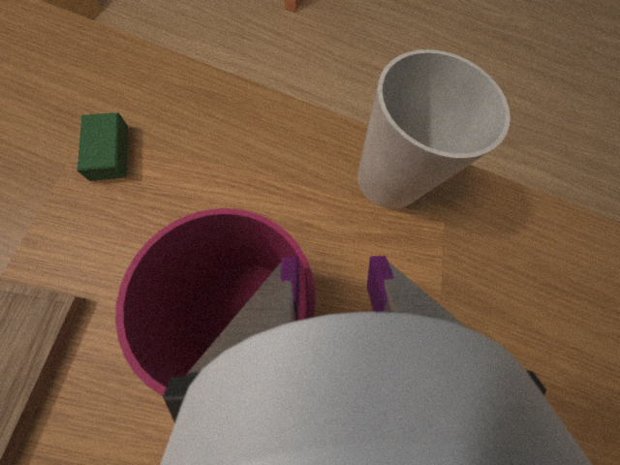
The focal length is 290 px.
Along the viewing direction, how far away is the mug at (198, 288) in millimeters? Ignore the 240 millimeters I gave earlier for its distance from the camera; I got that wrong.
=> approximately 216 millimeters
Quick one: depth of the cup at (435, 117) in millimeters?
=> approximately 240 millimeters
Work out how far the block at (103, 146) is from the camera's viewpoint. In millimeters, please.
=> approximately 241 millimeters
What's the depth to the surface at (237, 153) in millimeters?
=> approximately 274 millimeters
